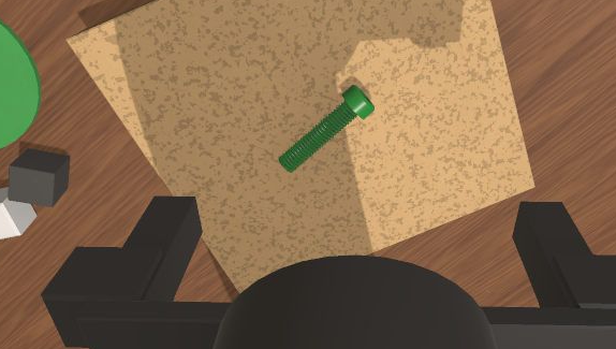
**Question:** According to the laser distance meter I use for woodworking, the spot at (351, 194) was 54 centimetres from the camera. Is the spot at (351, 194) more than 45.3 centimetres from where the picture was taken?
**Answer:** yes

